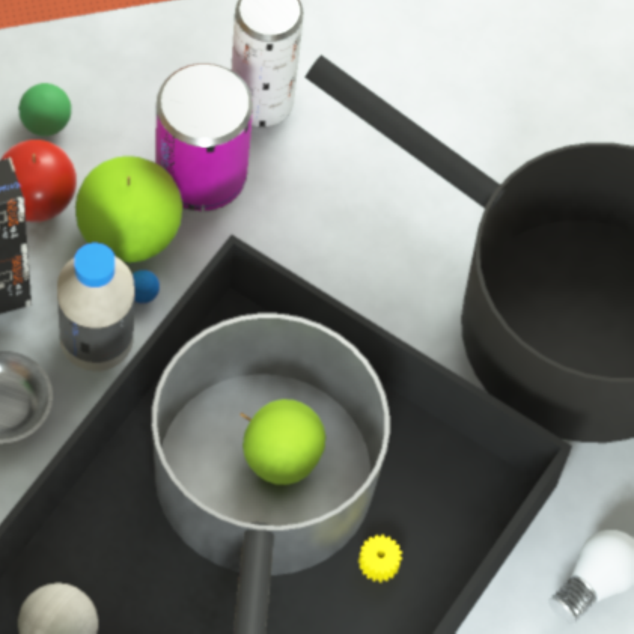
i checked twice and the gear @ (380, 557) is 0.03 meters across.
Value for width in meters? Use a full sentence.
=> The span of the gear @ (380, 557) from edge to edge is 0.03 meters.
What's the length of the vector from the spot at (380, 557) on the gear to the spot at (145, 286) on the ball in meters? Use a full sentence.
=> Measured point to point, the spot at (380, 557) on the gear and the spot at (145, 286) on the ball are 0.29 meters apart.
